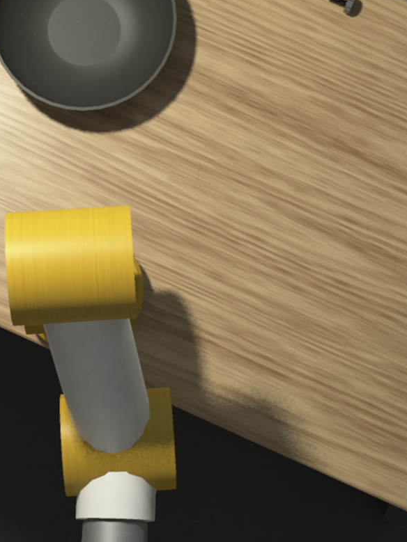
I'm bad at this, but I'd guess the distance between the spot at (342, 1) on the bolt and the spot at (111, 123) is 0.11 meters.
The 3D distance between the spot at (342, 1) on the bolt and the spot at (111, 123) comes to 0.26 meters.
